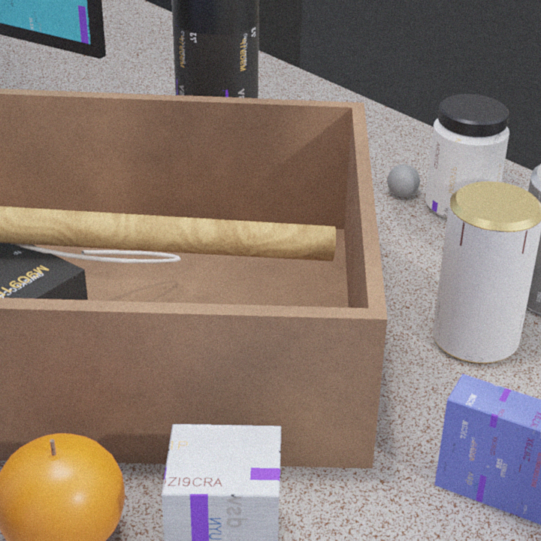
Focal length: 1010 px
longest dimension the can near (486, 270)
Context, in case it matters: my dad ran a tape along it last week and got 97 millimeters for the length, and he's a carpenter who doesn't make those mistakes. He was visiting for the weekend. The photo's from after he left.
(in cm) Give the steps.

Real size ≈ 9.7 cm (given)
There's nothing to calculate: the length is 9.7 cm.
